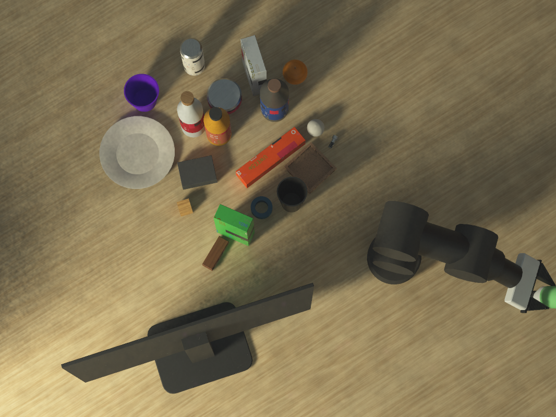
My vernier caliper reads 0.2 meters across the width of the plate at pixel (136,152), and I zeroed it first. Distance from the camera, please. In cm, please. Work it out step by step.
True size = 20.0 cm (from the question)
Edges: (99, 152), (174, 152)
Size in the image = 174 − 99 = 75 px
Focal length ≈ 1330 px
Depth = focal length × true size ÷ size in the image = 1330 × 20.0 ÷ 75 = 354.7 cm
